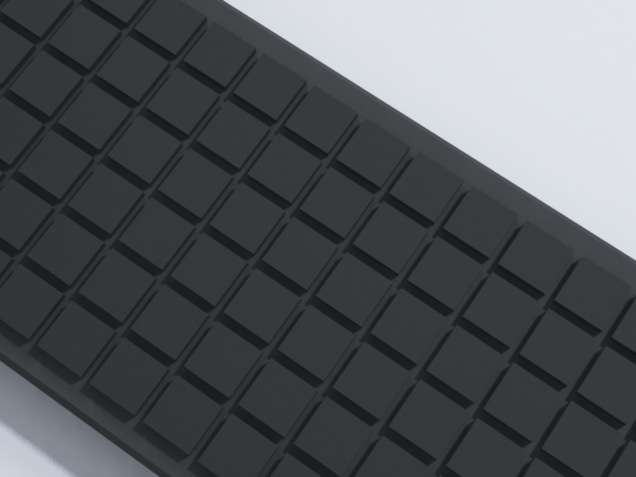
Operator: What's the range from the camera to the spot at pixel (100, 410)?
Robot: Its depth is about 0.315 meters.
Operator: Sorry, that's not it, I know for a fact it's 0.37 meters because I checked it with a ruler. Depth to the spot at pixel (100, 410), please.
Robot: The depth is 0.37 meters.
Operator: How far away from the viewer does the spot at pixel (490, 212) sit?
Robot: 0.385 meters from the camera.
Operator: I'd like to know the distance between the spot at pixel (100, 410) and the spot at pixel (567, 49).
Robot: 0.218 meters
